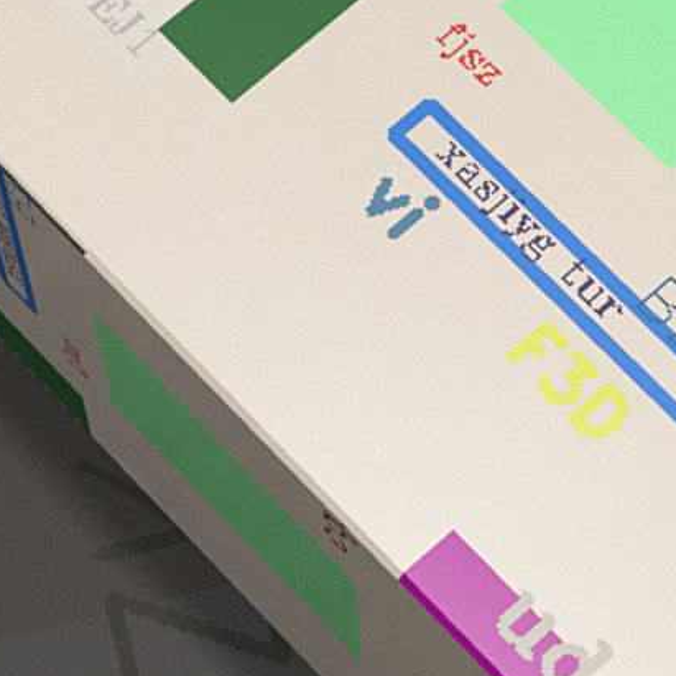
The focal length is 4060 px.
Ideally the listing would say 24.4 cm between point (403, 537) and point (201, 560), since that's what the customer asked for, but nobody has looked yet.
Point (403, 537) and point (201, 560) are 7.4 cm apart.
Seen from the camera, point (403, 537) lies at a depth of 40.7 cm.
